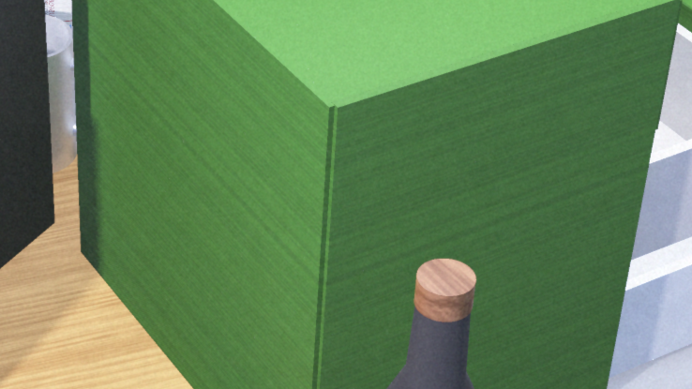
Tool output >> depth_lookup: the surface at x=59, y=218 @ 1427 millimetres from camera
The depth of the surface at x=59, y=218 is 1427 millimetres.
